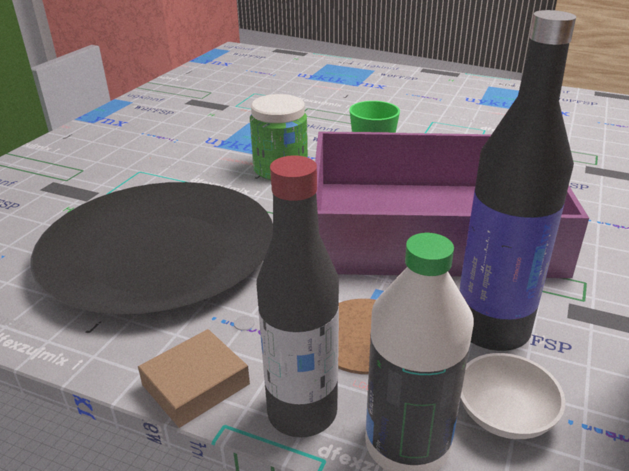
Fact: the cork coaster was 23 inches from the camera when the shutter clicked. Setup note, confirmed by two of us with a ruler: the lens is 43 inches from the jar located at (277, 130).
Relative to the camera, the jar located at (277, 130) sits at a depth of 43 inches.
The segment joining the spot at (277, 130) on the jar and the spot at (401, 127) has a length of 15.3 inches.
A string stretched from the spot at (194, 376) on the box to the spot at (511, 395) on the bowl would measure 14.6 inches.
